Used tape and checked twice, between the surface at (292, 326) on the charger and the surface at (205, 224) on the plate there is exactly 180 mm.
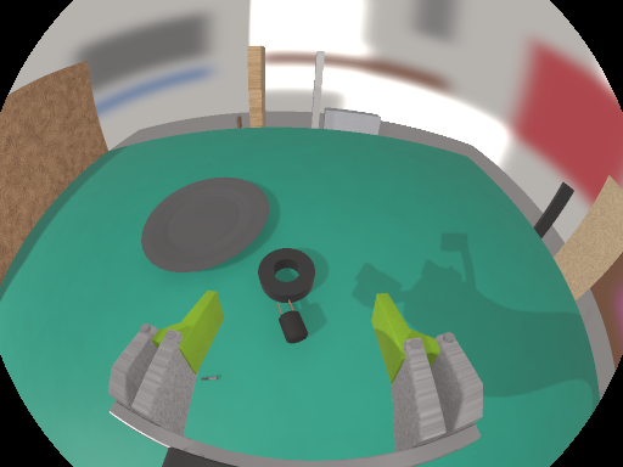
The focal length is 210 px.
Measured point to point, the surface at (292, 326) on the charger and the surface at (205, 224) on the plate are 180 mm apart.
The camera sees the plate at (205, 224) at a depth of 248 mm.
